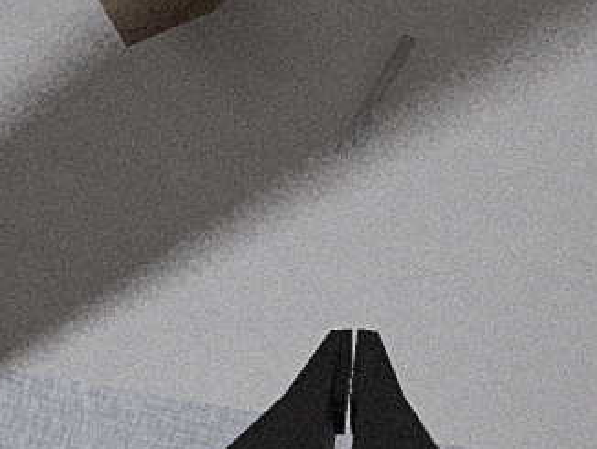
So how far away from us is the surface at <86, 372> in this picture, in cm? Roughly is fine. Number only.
33
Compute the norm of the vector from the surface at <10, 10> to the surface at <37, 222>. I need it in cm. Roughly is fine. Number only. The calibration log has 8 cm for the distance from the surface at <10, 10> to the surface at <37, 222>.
8
